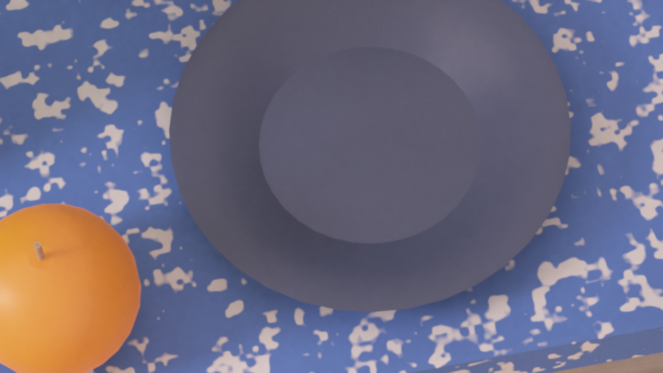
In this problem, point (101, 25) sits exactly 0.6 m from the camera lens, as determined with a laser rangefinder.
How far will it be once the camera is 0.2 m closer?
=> 0.4 m
